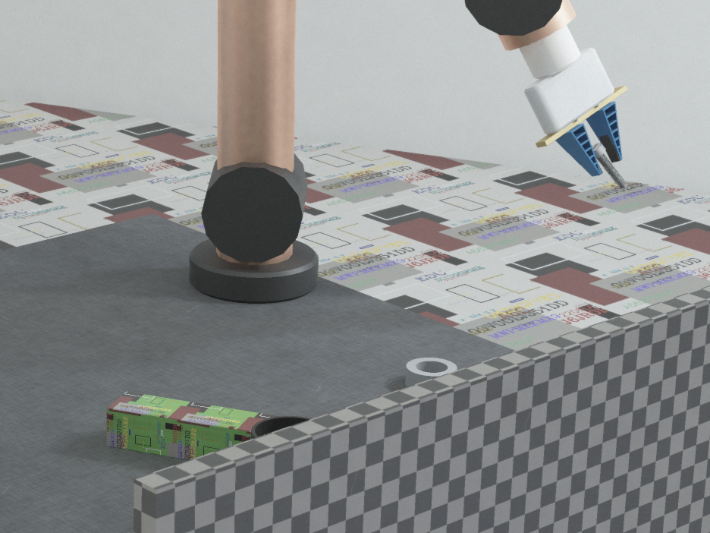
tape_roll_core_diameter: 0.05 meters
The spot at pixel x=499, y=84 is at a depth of 5.18 meters.
